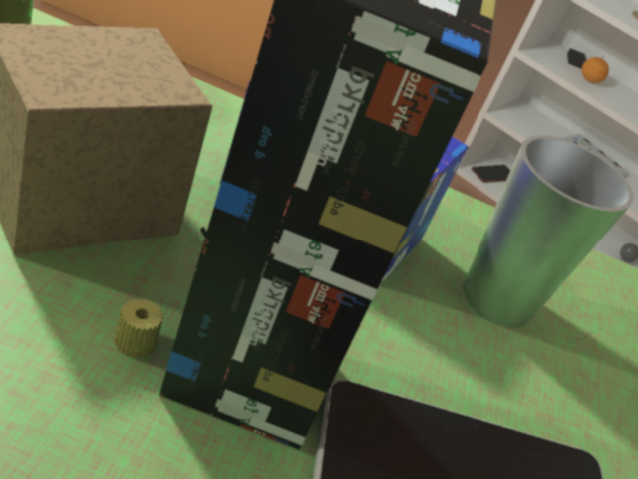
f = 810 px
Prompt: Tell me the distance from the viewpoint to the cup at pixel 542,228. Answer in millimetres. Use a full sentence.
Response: The camera sees the cup at pixel 542,228 at a depth of 454 mm.

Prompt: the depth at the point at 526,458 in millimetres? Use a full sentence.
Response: Relative to the camera, the point at 526,458 sits at a depth of 420 mm.

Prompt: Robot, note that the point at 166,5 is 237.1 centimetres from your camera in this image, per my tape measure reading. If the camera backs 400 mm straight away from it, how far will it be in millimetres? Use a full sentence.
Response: That would be 2771 mm.

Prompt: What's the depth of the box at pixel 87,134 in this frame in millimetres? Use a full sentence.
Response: The camera sees the box at pixel 87,134 at a depth of 400 mm.

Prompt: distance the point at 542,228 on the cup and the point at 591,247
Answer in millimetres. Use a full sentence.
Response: In the real scene, the point at 542,228 on the cup and the point at 591,247 are separated by 37 mm, point to point.

